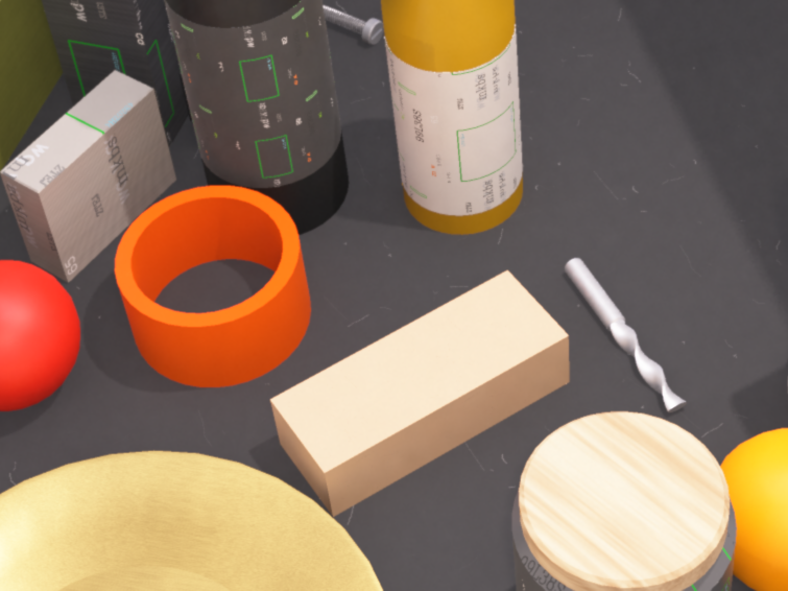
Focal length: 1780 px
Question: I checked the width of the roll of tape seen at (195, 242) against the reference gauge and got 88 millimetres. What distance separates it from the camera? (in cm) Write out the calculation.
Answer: Real size = 8.8 cm (as stated)
Edge pixels: (126, 308), (303, 264)
Apparent size = √((303 - 126)² + (308 - 264)²) = 182 px
Distance = focal length · real size / apparent size = 1780 · 8.8 / 182 = 86.1 cm
